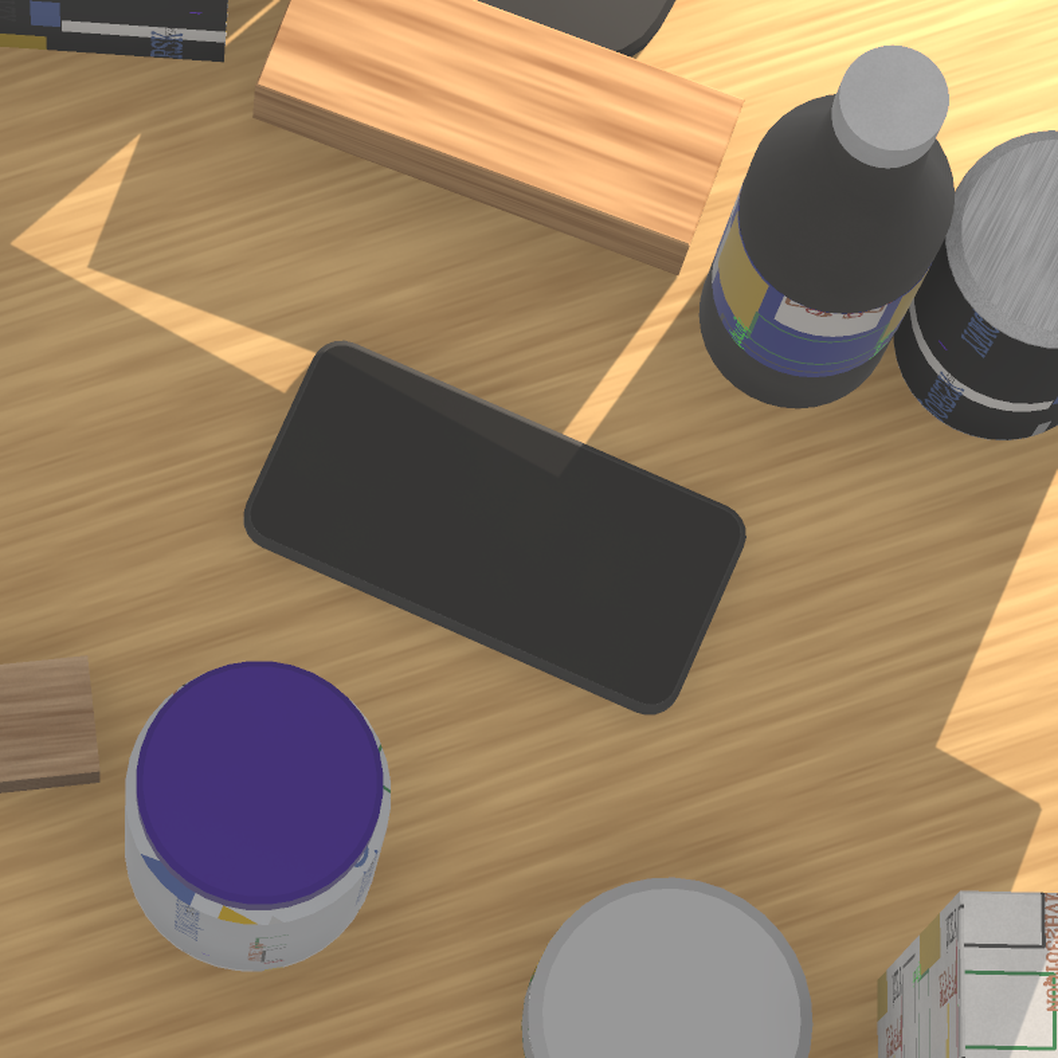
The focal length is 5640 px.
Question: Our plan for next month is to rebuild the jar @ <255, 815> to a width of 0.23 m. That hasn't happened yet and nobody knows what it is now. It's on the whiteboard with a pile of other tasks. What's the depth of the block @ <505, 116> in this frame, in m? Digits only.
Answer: 1.74

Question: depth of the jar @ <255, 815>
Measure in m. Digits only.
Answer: 1.61

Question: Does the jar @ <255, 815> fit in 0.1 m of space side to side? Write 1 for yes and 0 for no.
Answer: 1

